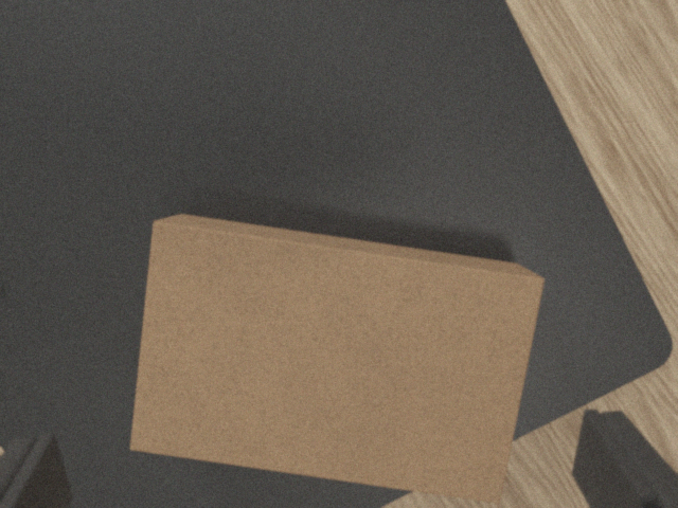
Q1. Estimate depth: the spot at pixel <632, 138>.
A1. 28 cm

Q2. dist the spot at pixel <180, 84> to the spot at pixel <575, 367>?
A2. 23.7 cm

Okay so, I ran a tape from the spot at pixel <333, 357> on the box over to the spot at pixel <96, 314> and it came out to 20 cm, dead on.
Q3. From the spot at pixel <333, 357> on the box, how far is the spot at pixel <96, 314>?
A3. 20 cm

